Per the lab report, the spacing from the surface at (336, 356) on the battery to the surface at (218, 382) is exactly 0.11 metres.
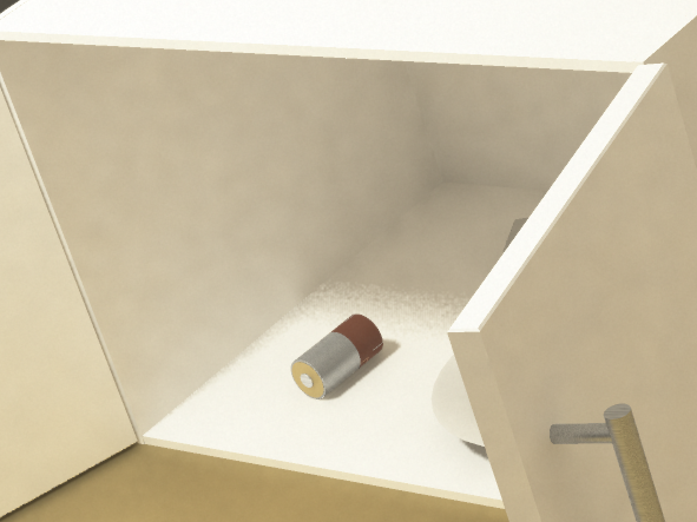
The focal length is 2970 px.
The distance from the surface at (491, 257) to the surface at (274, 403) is 0.2 metres.
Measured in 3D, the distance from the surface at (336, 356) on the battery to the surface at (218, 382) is 0.11 metres.
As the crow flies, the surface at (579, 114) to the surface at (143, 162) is 0.32 metres.
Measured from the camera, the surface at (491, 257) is 2.08 metres away.
